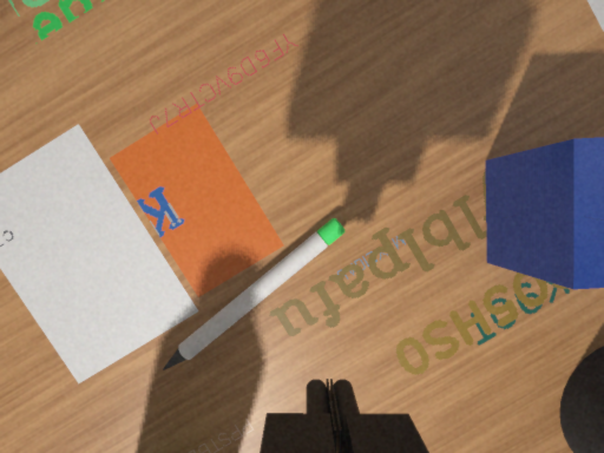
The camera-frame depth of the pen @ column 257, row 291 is 16.9 cm.
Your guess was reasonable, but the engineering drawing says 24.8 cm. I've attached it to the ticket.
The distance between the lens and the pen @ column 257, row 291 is 24.8 cm.
